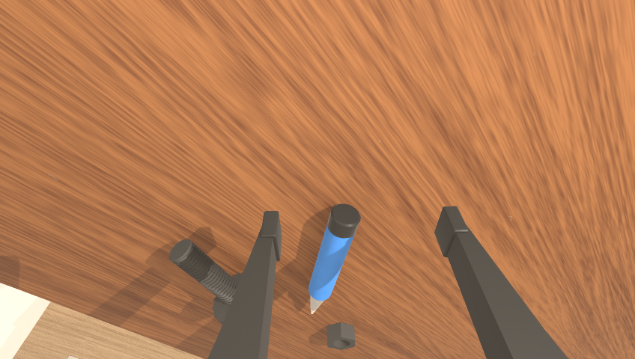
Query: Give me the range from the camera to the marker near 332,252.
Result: 19.4 centimetres
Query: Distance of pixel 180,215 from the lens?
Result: 19.9 centimetres
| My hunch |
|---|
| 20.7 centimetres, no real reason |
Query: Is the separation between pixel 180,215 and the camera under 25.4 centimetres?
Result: yep
